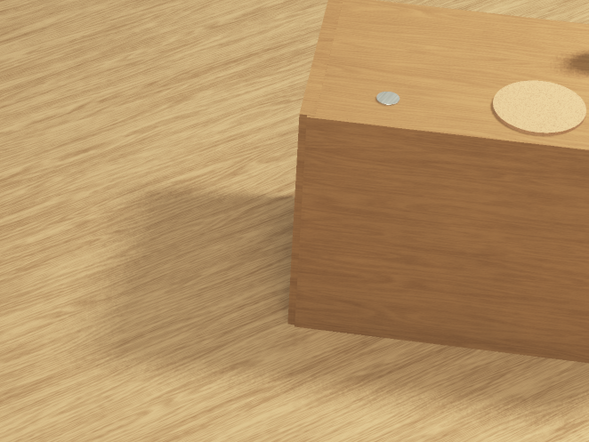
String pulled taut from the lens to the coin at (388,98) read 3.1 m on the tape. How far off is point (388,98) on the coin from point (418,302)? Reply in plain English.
Straight-line distance, point (388,98) on the coin to point (418,302): 0.28 m.
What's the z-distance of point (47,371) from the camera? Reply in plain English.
The camera is separated from point (47,371) by 3.16 m.
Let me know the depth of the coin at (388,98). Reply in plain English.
In camera coordinates, the coin at (388,98) has a depth of 3.1 m.
